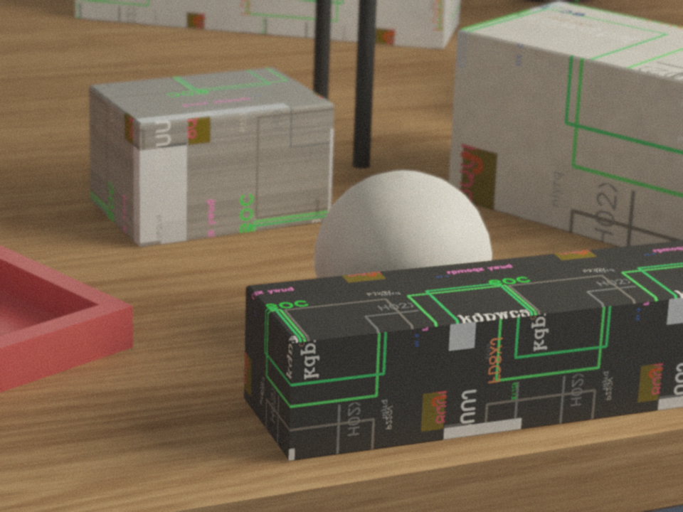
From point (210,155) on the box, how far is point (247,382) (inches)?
approx. 5.7 inches
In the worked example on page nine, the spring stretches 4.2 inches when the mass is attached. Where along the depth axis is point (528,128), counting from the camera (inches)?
approx. 28.3 inches
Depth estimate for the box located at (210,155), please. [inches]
approx. 27.1 inches
